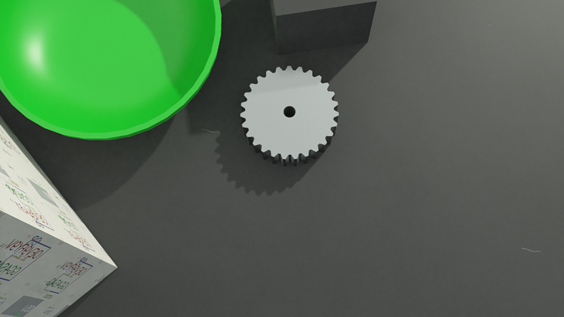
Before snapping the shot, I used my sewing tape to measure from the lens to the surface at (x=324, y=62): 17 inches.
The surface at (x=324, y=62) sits 17 inches from the camera.
